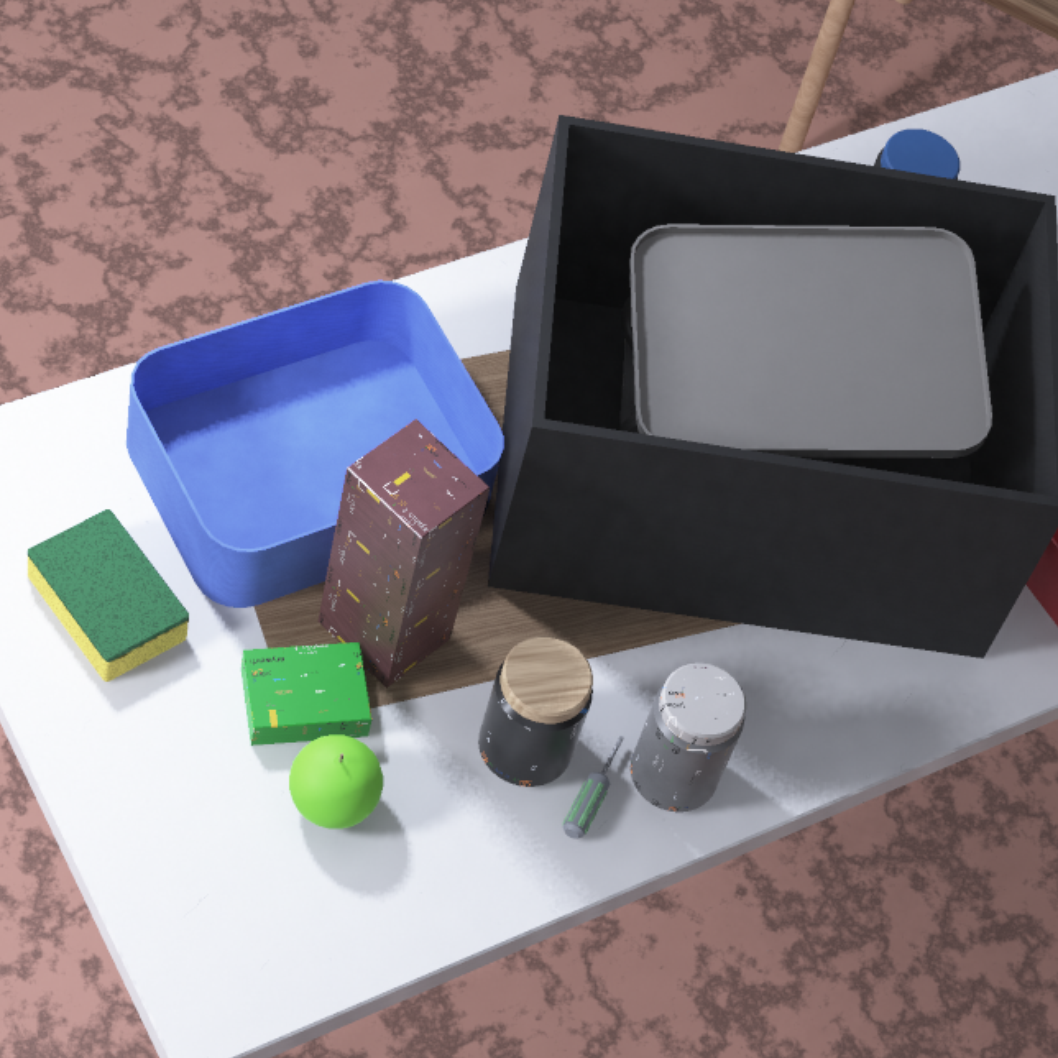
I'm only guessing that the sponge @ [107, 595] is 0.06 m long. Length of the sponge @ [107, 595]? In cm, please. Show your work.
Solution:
Distance from the camera ≈ 213.5 cm
Edge pixels: (62, 532), (152, 655)
Span in the image = √((152 - 62)² + (655 - 532)²) = 152 px
Focal length ≈ 2860 px
Physical span = distance from the camera × span in the image / focal length = 213.5 × 152 / 2860 = 11.3 cm
